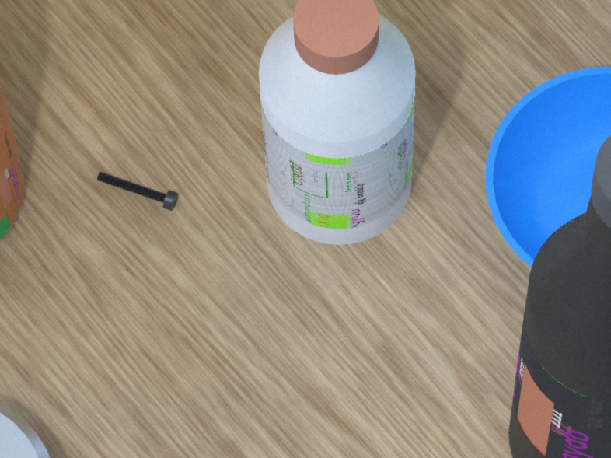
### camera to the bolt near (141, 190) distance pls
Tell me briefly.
It's roughly 107.1 cm from the lens.

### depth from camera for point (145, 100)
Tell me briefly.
Its depth is about 109.3 cm.

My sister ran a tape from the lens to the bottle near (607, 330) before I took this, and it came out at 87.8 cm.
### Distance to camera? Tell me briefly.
87.8 cm, going by the figure you gave.

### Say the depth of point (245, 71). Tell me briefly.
The depth is 109.7 cm.

